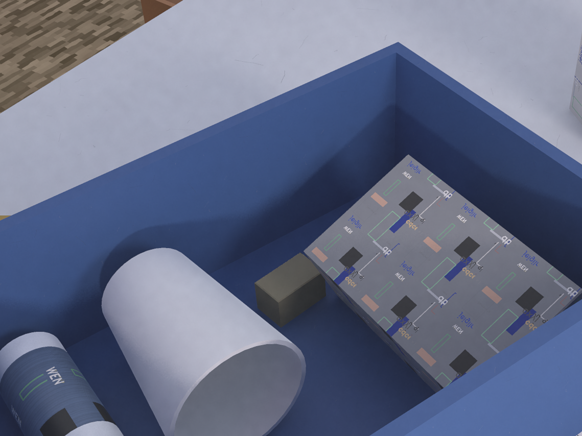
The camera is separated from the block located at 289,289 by 64.3 cm.
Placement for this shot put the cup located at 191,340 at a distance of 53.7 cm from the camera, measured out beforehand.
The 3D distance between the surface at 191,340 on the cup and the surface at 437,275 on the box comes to 15.1 cm.
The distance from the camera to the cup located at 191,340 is 53.7 cm.
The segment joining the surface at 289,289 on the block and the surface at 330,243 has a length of 4.8 cm.
